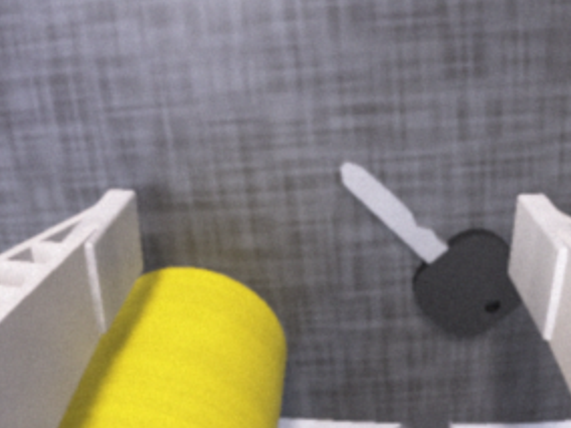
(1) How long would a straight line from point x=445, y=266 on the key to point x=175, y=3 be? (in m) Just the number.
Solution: 0.083
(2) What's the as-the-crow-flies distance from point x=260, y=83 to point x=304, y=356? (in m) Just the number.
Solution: 0.071
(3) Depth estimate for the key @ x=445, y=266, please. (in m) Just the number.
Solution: 0.14
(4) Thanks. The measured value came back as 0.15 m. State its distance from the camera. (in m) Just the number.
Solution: 0.15
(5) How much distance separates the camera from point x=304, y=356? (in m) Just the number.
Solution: 0.17
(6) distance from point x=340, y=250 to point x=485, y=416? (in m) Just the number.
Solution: 0.074
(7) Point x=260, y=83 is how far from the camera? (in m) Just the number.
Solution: 0.138
